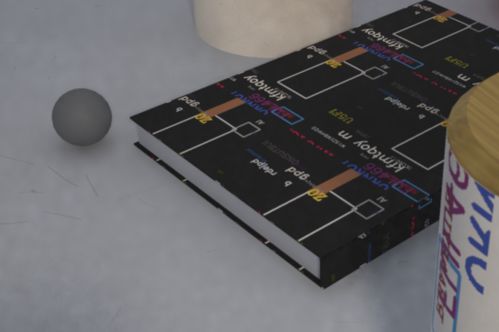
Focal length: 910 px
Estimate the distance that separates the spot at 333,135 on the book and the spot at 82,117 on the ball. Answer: About 10.9 cm
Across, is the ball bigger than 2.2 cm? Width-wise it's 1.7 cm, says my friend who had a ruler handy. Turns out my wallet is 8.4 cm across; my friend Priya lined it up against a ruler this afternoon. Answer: No
